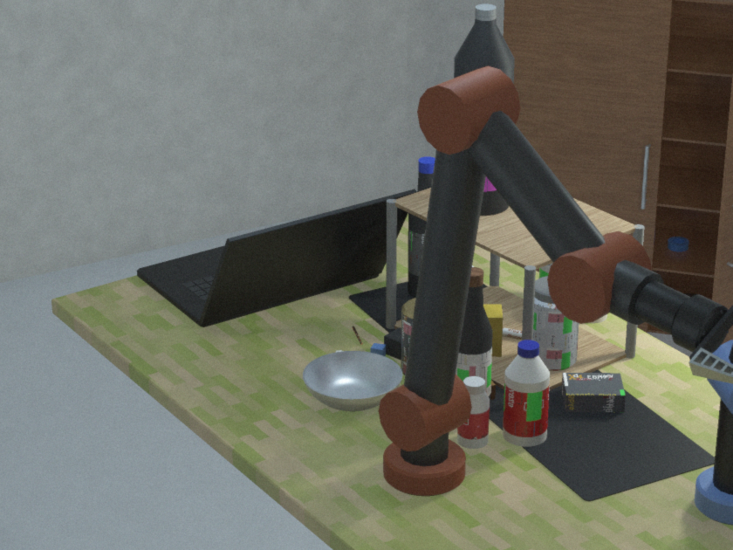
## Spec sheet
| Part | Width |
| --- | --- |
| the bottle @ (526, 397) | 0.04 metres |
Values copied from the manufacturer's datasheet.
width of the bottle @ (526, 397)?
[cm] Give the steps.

Real size = 4.0 cm (as stated)
There's nothing to calculate: the width is 4.0 cm.
